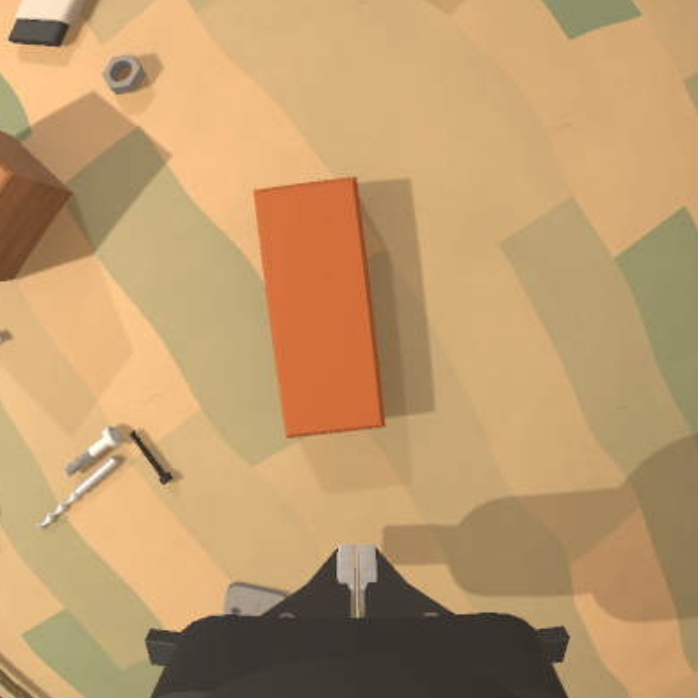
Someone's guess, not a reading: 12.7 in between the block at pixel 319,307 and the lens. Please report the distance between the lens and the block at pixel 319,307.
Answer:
5.9 in
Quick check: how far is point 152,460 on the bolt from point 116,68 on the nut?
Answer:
5.6 in
